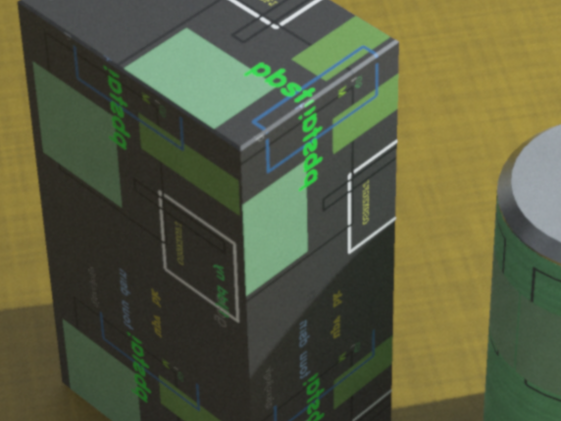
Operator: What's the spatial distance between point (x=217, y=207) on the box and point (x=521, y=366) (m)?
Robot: 0.115
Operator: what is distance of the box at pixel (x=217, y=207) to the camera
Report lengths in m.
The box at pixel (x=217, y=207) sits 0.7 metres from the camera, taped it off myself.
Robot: 0.7
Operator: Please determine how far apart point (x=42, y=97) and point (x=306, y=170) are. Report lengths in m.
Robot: 0.09
